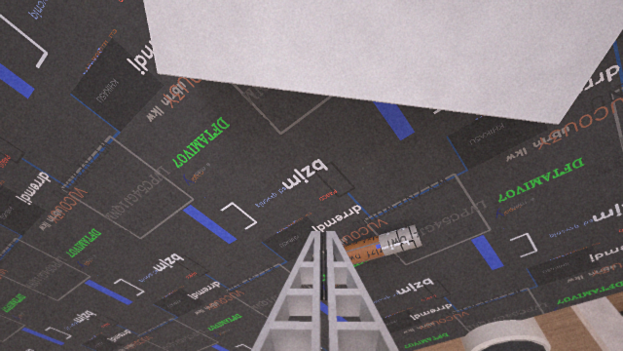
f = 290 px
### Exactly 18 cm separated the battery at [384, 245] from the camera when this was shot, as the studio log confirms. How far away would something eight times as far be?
144 cm.

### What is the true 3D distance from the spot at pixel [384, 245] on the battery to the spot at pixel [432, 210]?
3.6 cm.

